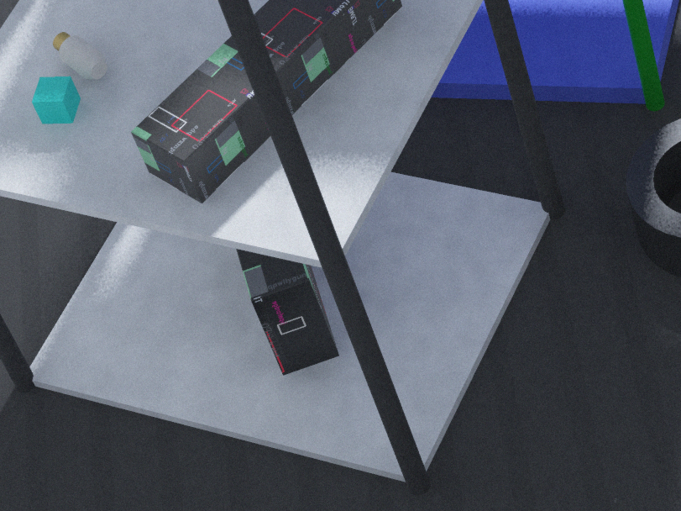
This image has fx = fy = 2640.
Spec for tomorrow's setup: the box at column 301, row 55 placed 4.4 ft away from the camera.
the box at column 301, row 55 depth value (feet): 5.5
